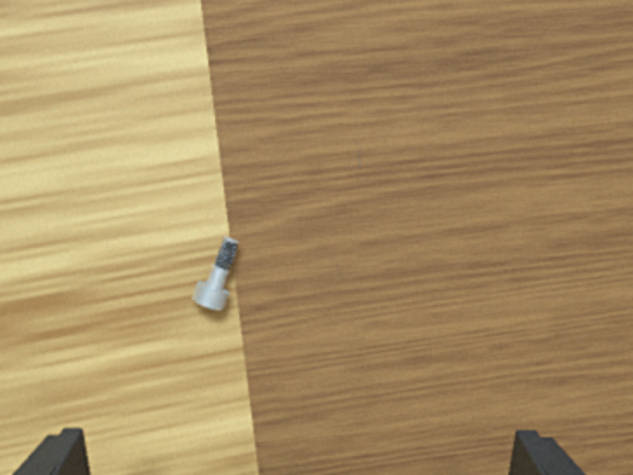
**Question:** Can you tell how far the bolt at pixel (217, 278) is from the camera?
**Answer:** about 0.18 metres

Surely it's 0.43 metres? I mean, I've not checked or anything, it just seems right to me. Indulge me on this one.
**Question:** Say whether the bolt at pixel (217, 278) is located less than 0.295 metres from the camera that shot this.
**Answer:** yes

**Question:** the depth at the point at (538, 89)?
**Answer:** about 0.201 metres

